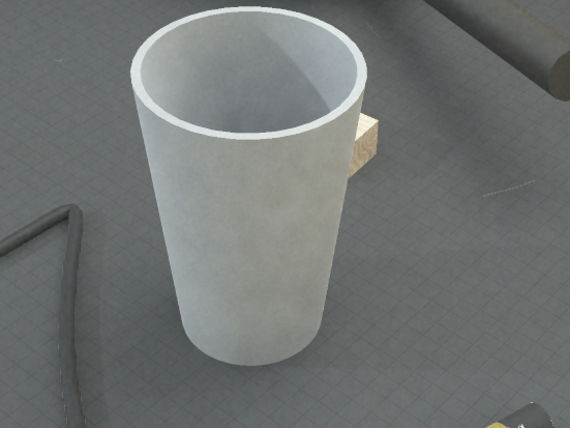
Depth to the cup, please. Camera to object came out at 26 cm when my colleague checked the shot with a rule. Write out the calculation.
Distance ≈ 26.0 cm (given)
There's nothing to calculate: the depth is 26.0 cm.
